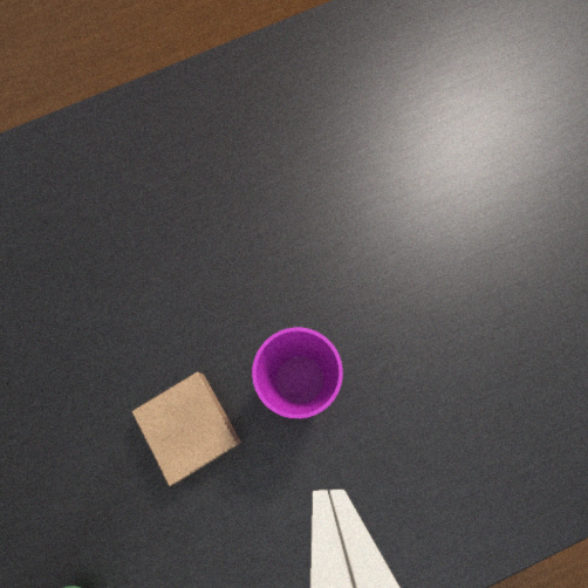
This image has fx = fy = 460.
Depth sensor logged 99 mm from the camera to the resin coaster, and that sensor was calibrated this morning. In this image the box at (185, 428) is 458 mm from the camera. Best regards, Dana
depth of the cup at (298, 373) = 493 mm
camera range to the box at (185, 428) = 458 mm
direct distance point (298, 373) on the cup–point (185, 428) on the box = 129 mm
